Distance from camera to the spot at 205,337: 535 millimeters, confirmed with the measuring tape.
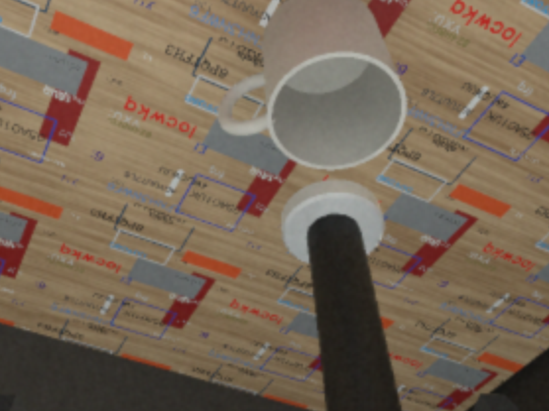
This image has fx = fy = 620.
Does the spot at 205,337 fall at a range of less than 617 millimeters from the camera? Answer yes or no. Yes.
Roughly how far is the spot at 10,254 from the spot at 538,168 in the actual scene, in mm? 384 millimeters.
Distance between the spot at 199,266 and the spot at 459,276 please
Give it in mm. 203 millimeters.
